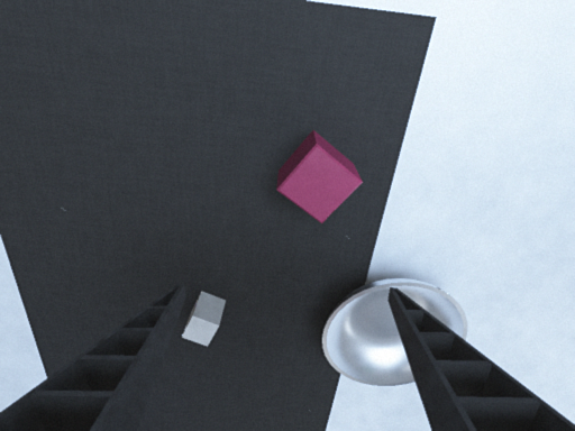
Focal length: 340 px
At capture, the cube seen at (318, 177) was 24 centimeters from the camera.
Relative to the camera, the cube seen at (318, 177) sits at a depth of 24 centimeters.
